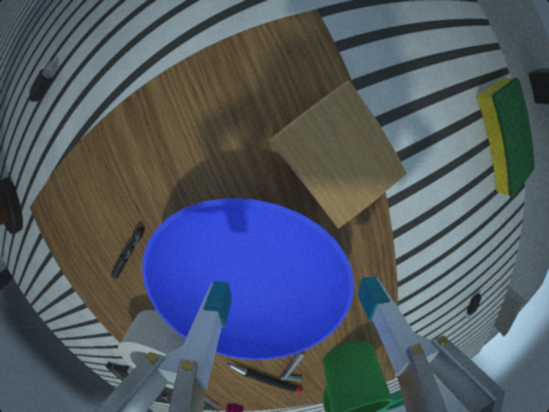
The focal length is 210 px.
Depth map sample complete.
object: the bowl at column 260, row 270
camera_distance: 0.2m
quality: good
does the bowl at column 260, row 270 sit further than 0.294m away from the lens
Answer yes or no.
No.

